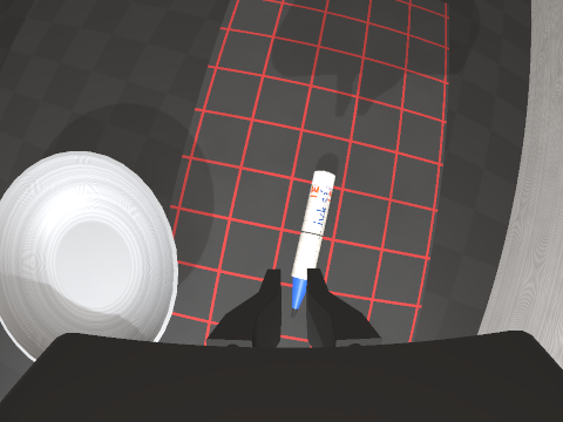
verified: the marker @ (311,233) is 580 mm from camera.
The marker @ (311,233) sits 580 mm from the camera.
